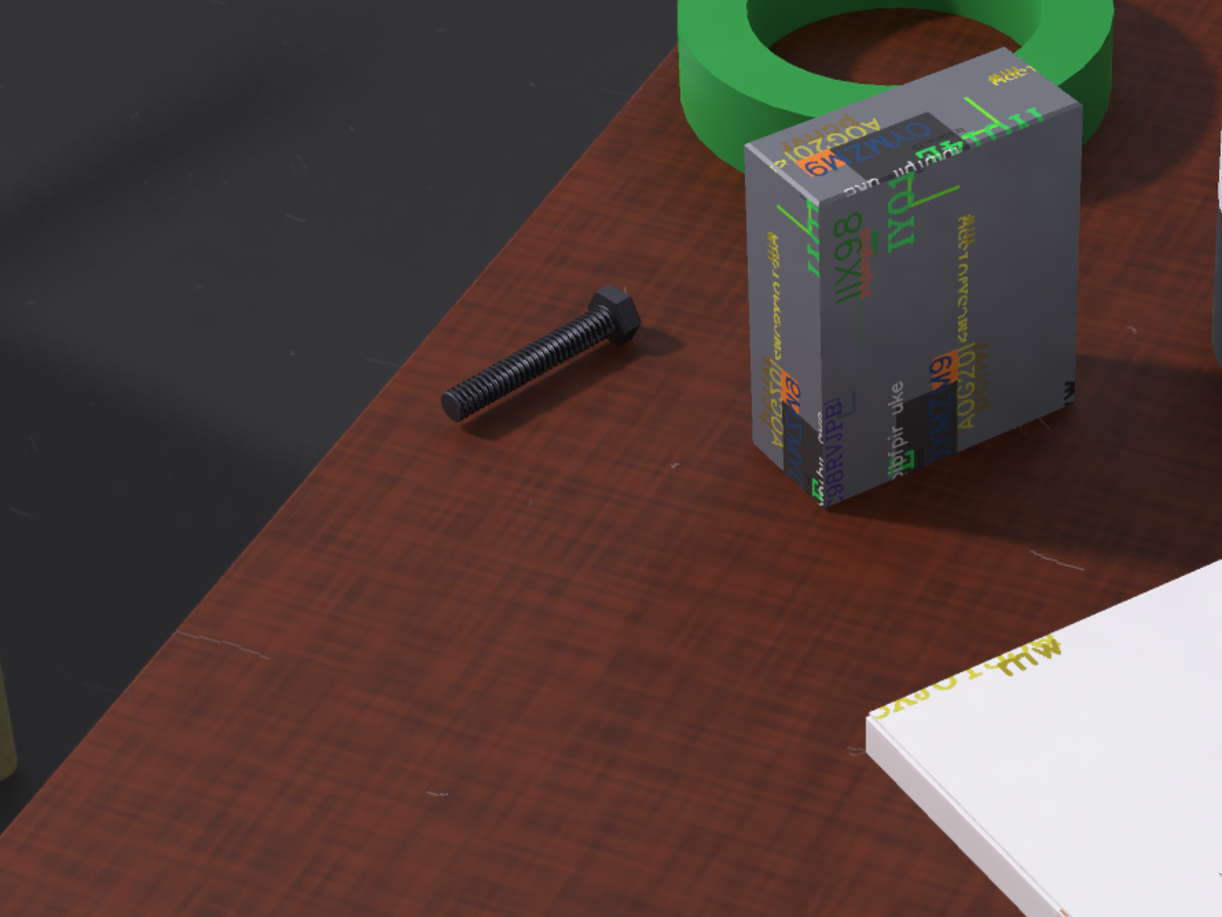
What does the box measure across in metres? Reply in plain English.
The box has a width of 0.076 metres.
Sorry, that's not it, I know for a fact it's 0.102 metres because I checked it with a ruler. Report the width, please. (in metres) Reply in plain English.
The box has a width of 0.102 metres.
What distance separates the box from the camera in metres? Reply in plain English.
In camera coordinates, the box has a depth of 1.204 metres.
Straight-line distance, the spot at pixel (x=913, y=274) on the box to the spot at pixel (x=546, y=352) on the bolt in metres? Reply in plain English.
Measured in 3D, the distance from the spot at pixel (x=913, y=274) on the box to the spot at pixel (x=546, y=352) on the bolt is 0.14 metres.
